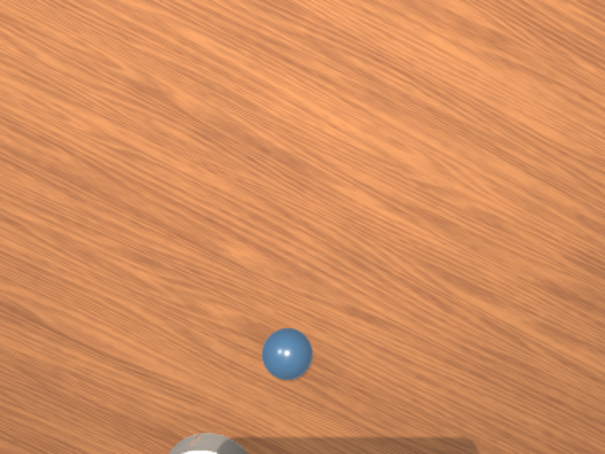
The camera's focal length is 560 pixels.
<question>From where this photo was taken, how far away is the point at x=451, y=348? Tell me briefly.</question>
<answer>The z-distance from the camera to the point at x=451, y=348 is 484mm.</answer>
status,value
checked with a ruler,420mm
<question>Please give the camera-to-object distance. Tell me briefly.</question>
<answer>In camera coordinates, the point at x=451, y=348 has a depth of 420mm.</answer>
